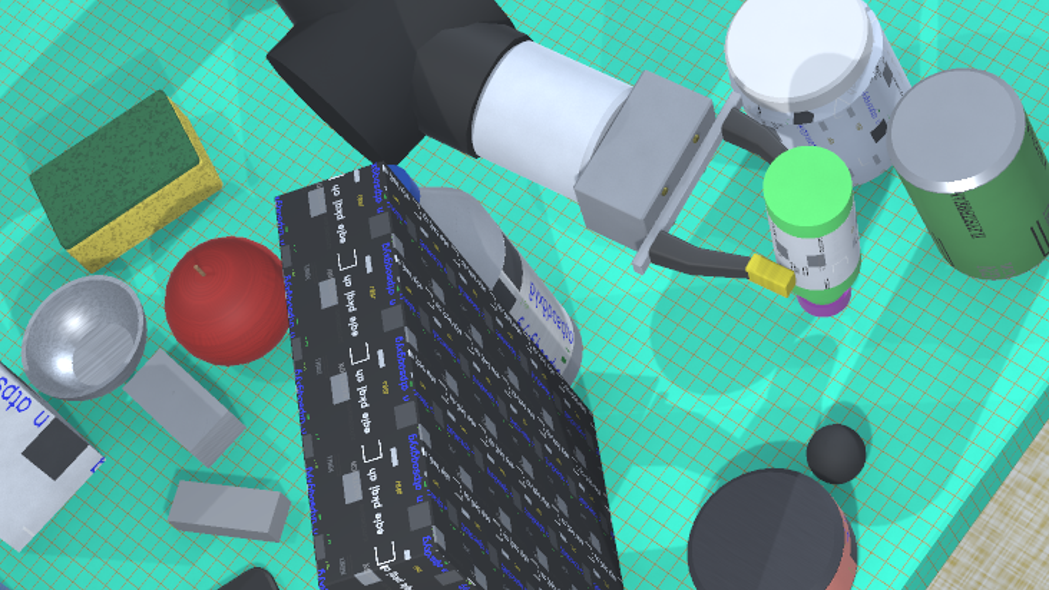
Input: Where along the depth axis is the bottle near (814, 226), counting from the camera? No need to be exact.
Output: 1.5 m
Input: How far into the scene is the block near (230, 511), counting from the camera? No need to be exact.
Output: 1.7 m
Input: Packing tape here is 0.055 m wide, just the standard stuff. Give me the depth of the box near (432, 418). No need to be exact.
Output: 1.4 m
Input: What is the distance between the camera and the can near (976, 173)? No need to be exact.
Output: 1.5 m
